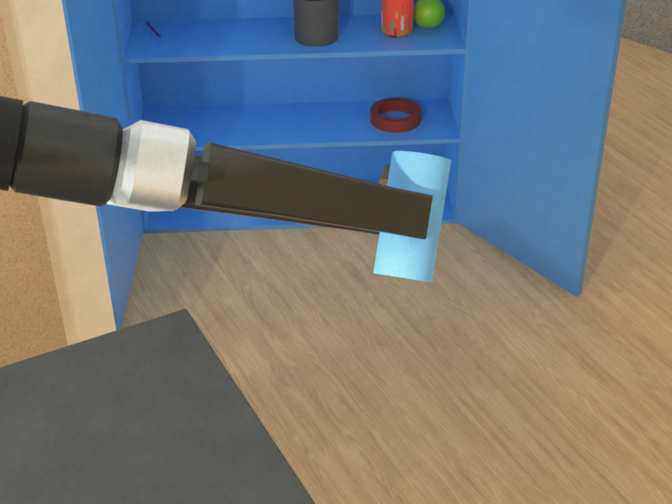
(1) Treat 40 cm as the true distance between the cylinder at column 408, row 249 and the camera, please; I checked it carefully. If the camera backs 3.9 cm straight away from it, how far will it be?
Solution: 43.9 cm
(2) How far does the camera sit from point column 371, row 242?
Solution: 160.7 cm
